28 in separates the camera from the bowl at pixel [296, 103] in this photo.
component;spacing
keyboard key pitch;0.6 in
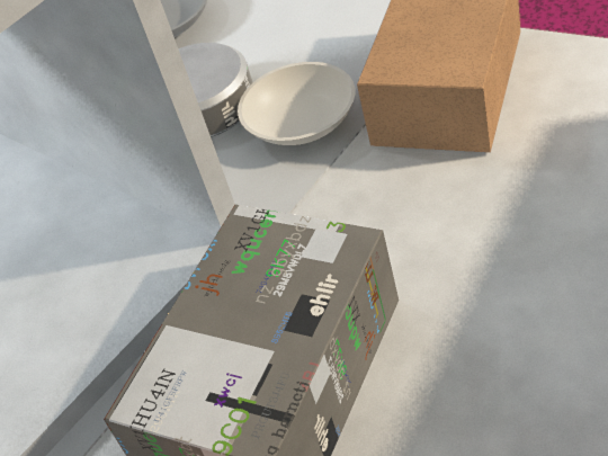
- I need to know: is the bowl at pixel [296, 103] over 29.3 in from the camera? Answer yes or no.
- No.
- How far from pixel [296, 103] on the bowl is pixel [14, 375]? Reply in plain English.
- The segment joining pixel [296, 103] on the bowl and pixel [14, 375] has a length of 10.6 in.
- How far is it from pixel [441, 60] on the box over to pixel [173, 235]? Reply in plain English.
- Pixel [441, 60] on the box and pixel [173, 235] are 7.9 in apart.
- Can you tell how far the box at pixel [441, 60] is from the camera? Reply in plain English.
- The distance from the camera to the box at pixel [441, 60] is 24.8 in.
